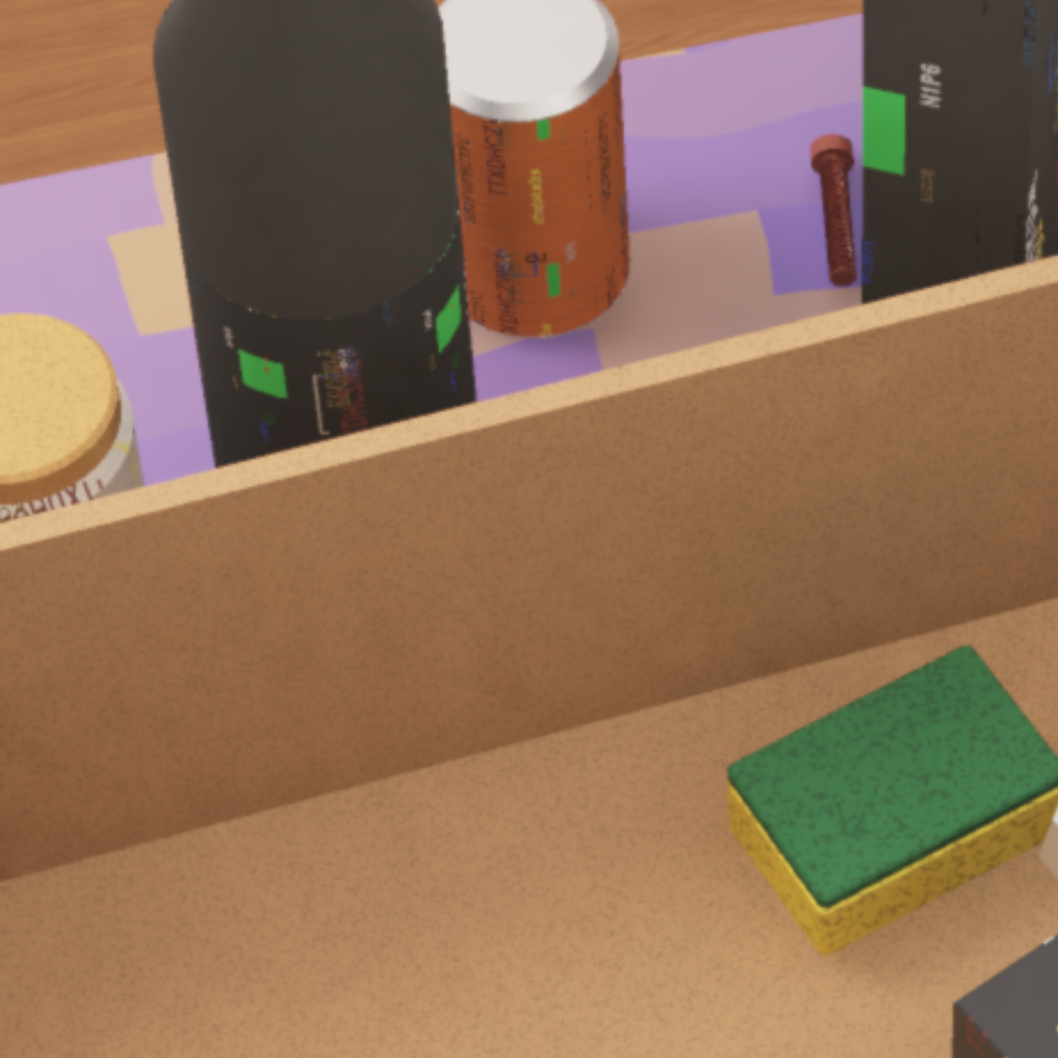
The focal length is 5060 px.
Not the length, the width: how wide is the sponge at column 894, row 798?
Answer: Approx. 0.07 m
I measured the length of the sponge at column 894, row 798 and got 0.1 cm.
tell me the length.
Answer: About 0.1 m, going by the photo. Is 0.1 cm a typo?
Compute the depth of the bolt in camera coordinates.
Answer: Approx. 1.77 m
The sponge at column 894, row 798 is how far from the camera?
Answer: Approx. 1.58 m
